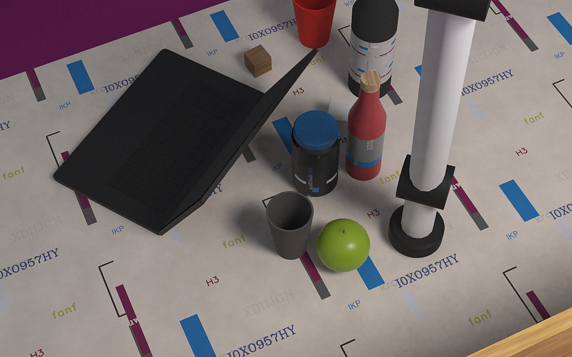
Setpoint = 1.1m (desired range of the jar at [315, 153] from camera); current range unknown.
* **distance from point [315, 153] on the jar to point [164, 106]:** 0.3m
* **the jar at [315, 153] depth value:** 1.4m
